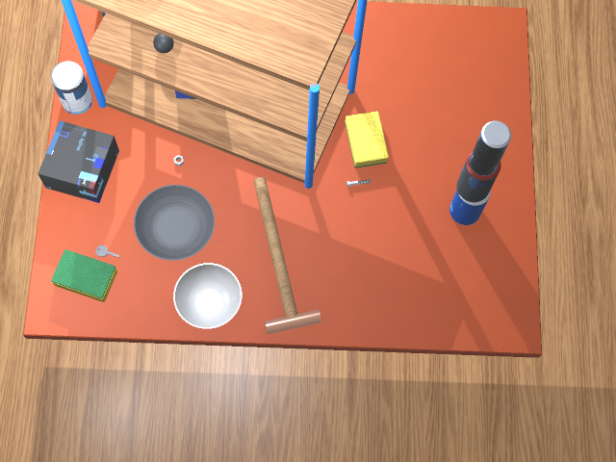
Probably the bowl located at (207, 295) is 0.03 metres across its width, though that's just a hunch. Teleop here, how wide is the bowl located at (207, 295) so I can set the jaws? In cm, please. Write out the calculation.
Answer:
Distance: about 210.3 cm
Opposite edges: (183, 319), (231, 271)
Size in the image = sqrt((231 - 183)^2 + (319 - 271)^2) = 68 px
Focal length: about 1060 px
Physical size = distance * size in the image / focal length = 210.3 * 68 / 1060 = 13.5 cm
